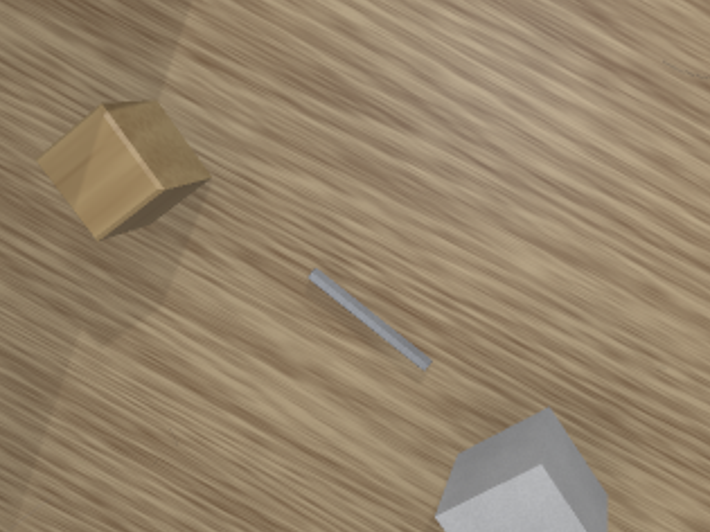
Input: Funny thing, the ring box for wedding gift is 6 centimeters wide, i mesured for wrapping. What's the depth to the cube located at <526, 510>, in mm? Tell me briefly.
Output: The distance between the lens and the cube located at <526, 510> is 172 mm.
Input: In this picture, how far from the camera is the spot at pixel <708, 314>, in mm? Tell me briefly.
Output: Along the camera's viewing axis, the spot at pixel <708, 314> is 176 mm out.
